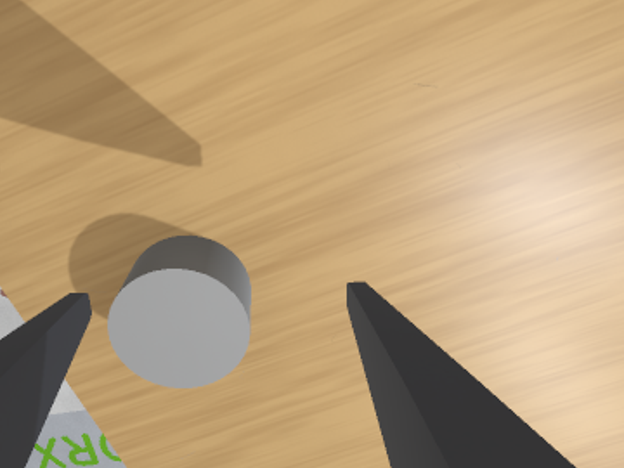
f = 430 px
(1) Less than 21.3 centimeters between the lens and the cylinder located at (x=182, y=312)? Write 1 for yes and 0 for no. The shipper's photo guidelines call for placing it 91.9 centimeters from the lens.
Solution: 1
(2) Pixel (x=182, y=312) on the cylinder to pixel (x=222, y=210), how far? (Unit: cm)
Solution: 4.1 centimeters
